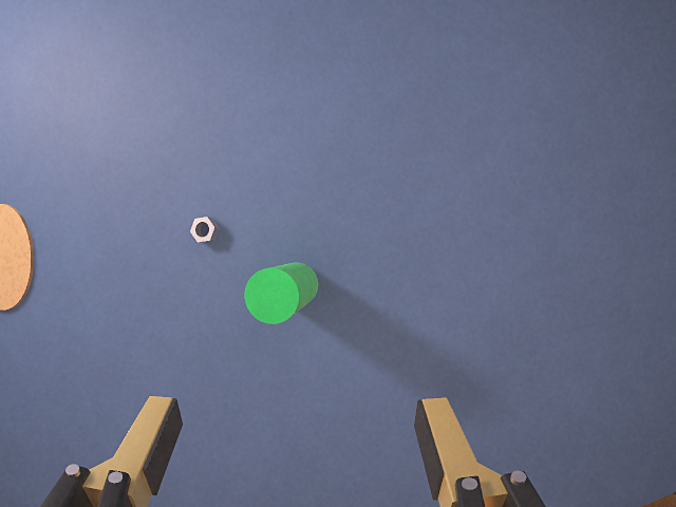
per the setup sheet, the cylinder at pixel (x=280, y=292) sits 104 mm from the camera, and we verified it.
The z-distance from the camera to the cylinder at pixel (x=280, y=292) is 104 mm.
